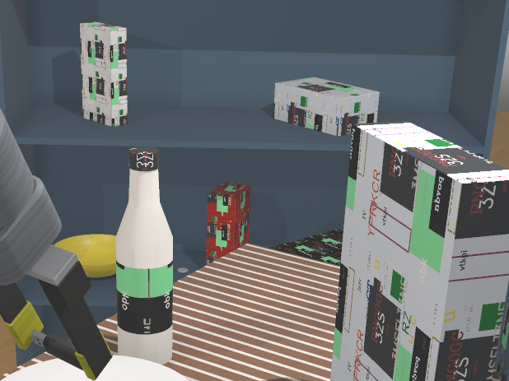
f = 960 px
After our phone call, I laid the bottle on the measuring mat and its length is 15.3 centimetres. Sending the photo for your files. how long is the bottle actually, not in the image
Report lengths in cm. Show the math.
True span = 15.3 cm (from the question)
No estimate is needed, so the answer is 15.3 cm.
